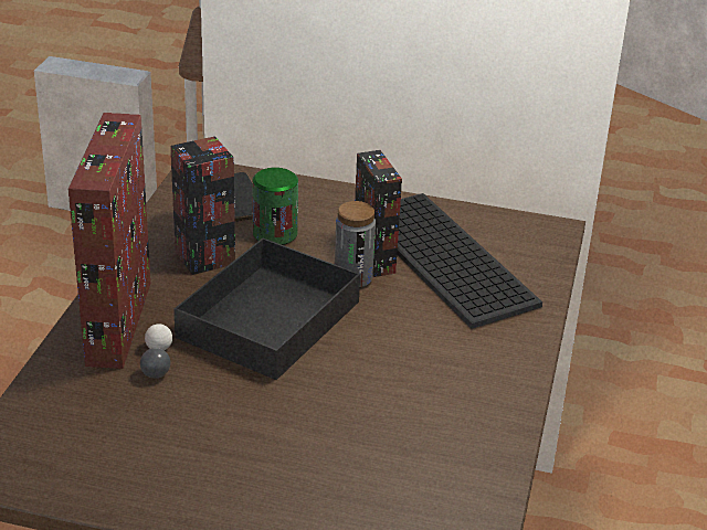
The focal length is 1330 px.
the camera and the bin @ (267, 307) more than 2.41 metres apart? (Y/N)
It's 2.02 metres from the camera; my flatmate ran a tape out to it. N
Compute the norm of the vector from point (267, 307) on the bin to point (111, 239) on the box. roughly 0.33 metres
